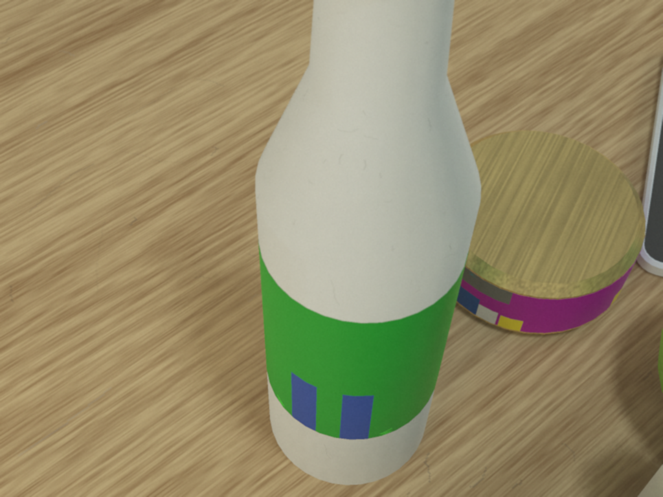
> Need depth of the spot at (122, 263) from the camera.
40.5 centimetres
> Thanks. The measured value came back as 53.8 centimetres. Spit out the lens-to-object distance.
53.8 centimetres
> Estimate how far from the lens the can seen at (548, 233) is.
49.9 centimetres
